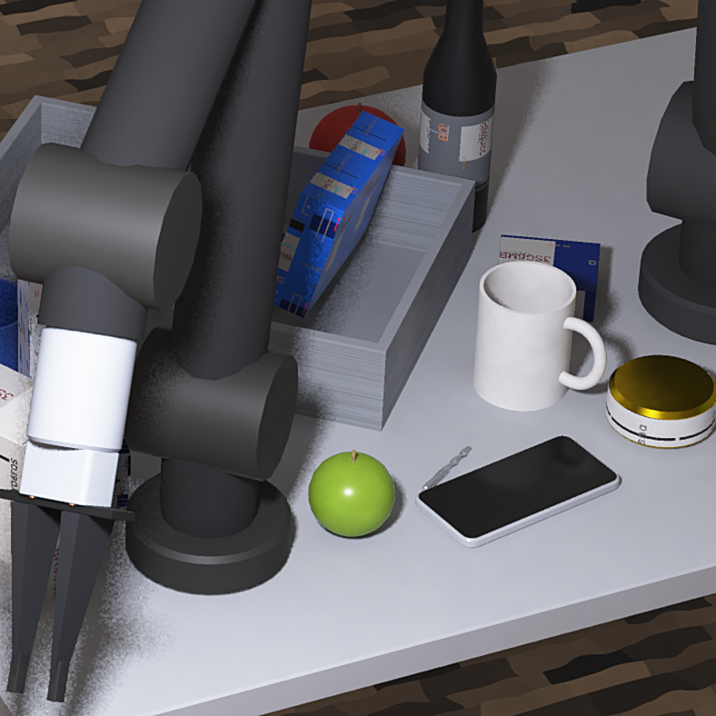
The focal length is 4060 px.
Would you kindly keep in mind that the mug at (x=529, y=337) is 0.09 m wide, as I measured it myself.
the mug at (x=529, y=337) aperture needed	0.09 m.
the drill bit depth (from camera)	2.82 m.
